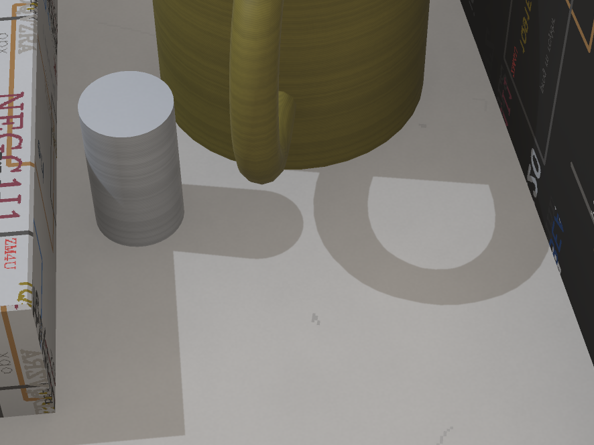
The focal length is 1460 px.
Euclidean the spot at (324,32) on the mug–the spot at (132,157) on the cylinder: 0.051 metres.
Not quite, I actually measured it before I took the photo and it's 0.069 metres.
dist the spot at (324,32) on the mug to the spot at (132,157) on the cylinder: 0.069 metres.
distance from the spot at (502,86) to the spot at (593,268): 0.097 metres.
